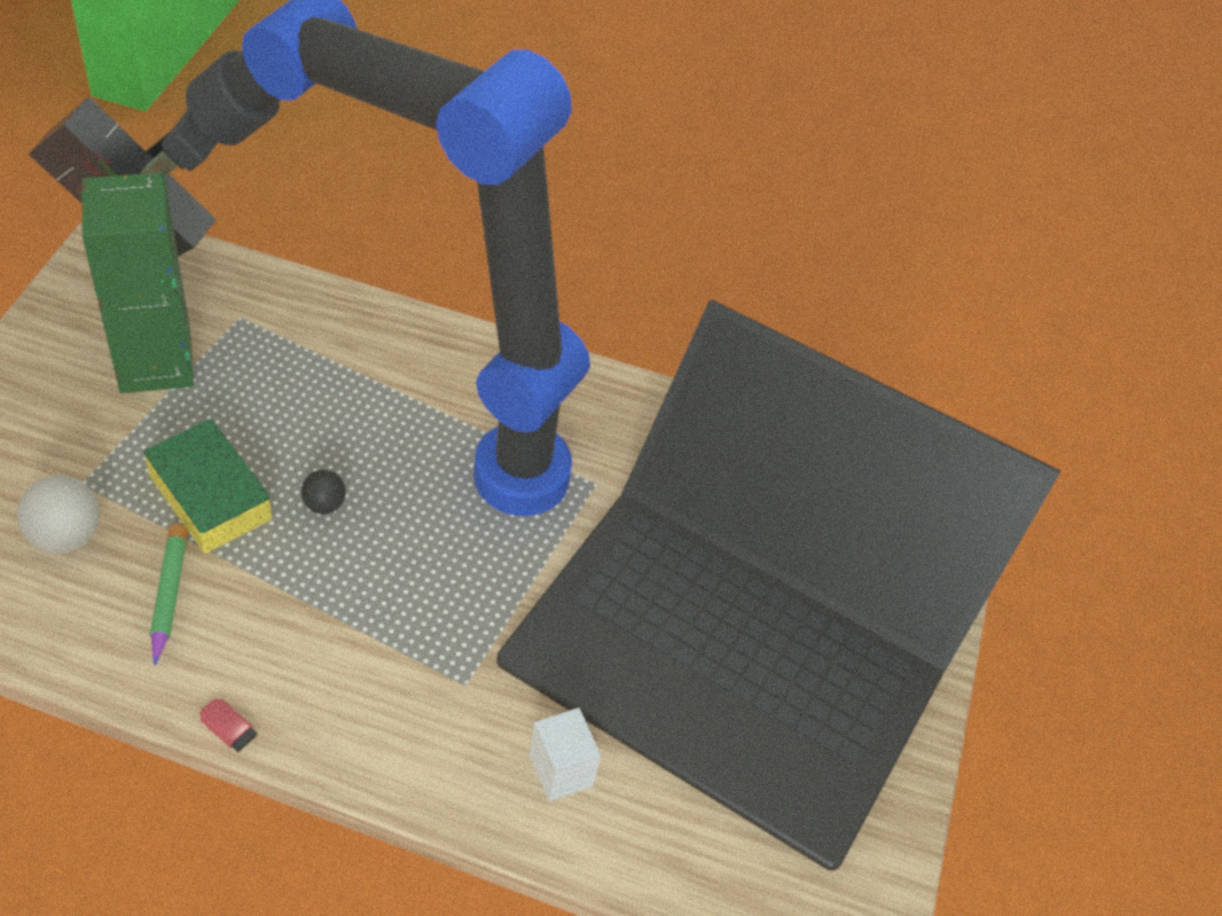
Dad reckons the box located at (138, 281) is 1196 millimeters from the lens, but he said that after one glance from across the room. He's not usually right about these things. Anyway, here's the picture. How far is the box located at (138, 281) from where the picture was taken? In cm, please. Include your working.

Real size ≈ 7.4 cm
Opposite edges: (96, 289), (180, 275)
Apparent size = sqrt((180 - 96)^2 + (289 - 275)^2) = 85 px
Focal length ≈ 1400 px
Distance = focal length * real size / apparent size = 1400 * 7.4 / 85 = 121.9 cm
